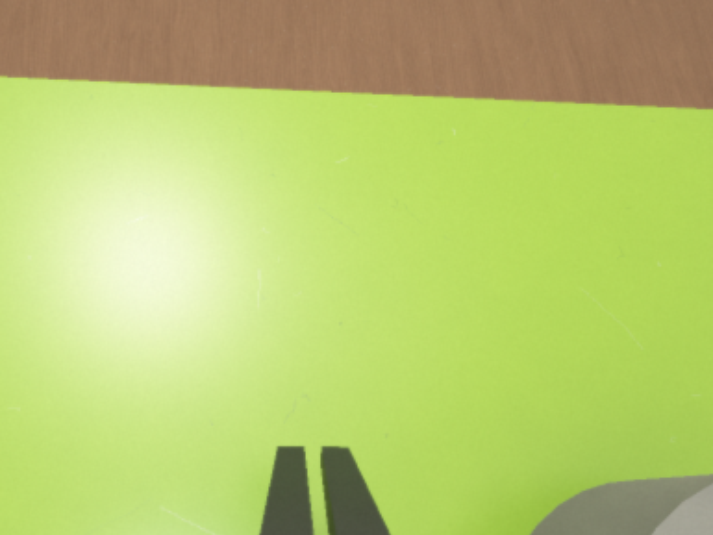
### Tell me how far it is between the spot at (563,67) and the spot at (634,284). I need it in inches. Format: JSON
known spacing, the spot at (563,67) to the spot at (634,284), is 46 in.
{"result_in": 46}

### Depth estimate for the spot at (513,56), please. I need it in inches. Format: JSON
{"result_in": 48.6}

